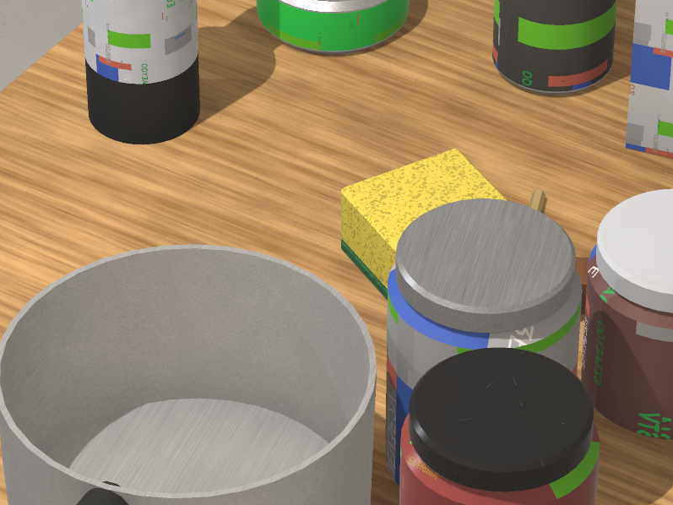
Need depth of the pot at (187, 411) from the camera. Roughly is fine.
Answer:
1.6 m
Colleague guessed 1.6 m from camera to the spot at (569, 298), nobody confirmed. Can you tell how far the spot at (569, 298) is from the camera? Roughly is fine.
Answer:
1.5 m
